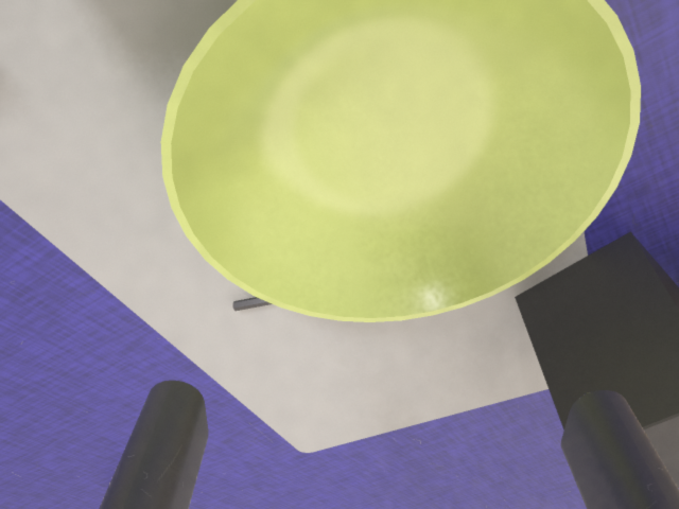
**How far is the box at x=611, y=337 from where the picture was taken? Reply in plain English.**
I'd say 10 in.

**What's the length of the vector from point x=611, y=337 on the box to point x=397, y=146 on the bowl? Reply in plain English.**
I'd say 5.1 in.

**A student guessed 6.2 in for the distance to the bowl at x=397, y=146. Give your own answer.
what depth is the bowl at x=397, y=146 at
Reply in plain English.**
About 8.7 in.

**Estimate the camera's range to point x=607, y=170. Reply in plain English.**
About 7.9 in from the camera.

